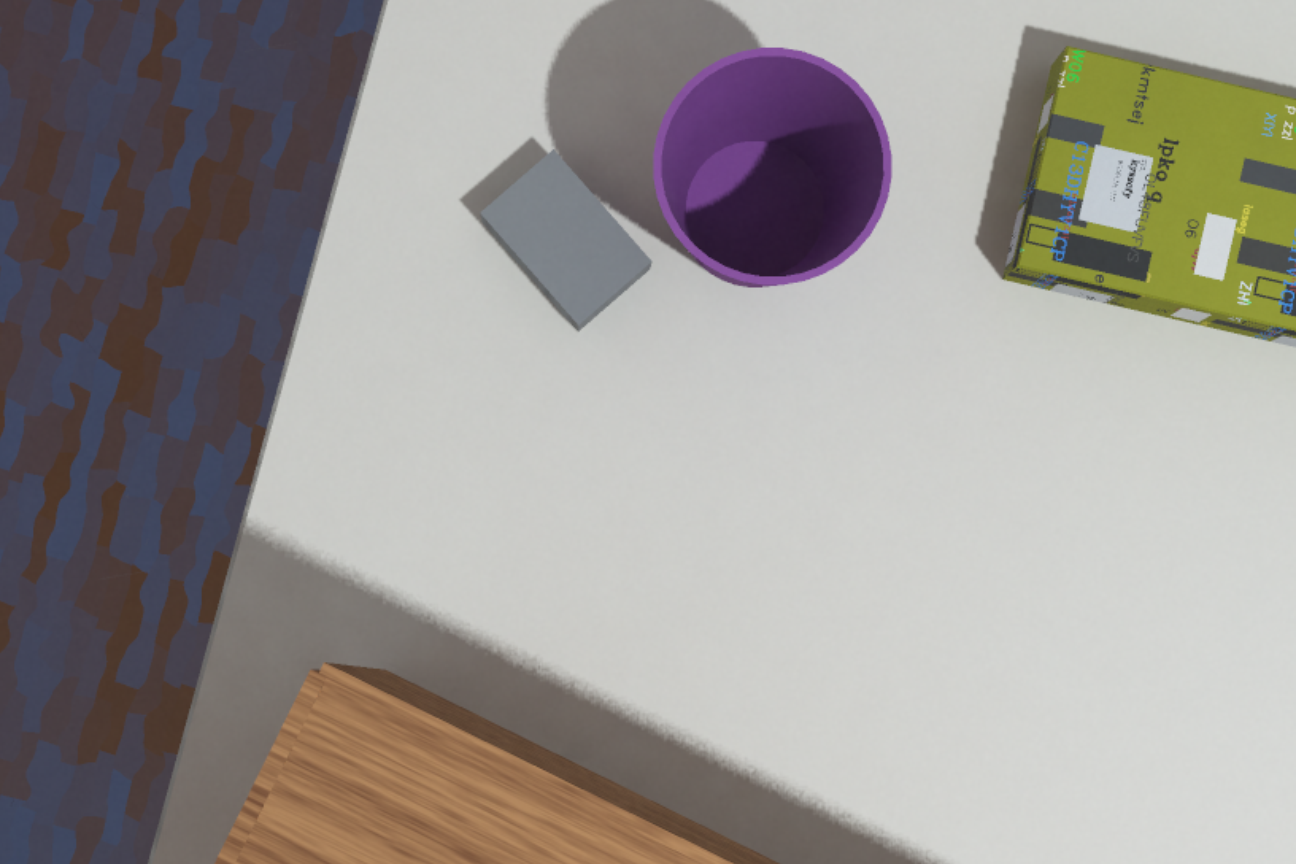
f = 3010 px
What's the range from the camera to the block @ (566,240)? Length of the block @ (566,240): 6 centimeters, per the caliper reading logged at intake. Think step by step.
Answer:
True size ≈ 6.0 cm (your figure)
Endpoints: (516, 183), (616, 298)
Size in the image = √((616 − 516)² + (298 − 183)²) = 152 px
Distance from the camera = focal length × true size ÷ size in the image = 3010 × 6.0 ÷ 152 = 118.8 cm
